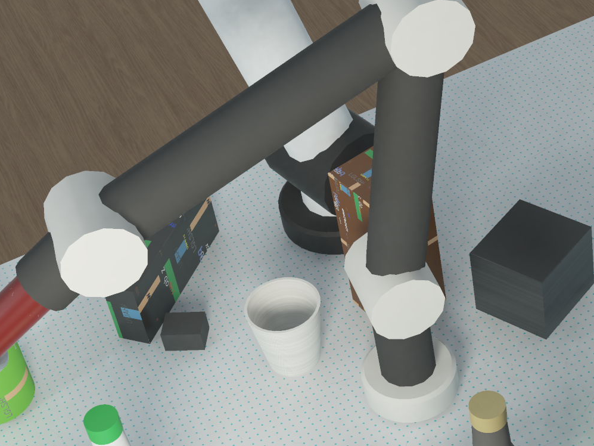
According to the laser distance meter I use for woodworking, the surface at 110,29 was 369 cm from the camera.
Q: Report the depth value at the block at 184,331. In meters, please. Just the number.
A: 1.65
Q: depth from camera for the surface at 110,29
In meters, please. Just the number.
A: 3.69
